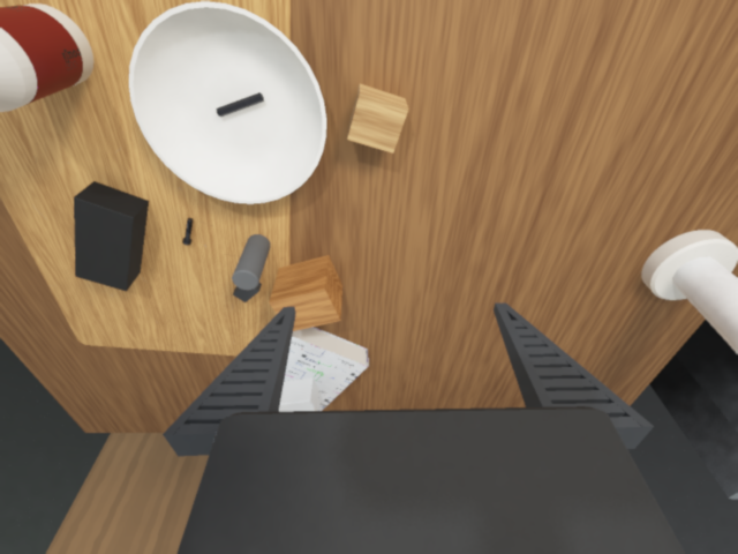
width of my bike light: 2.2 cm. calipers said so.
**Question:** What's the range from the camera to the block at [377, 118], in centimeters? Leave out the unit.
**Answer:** 30.5

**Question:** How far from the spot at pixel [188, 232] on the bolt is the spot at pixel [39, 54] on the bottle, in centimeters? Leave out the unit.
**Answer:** 18.2

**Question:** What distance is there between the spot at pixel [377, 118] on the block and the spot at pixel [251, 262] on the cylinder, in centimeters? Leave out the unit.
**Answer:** 18.2

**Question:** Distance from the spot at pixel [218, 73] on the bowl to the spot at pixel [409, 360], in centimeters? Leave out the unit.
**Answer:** 42.8

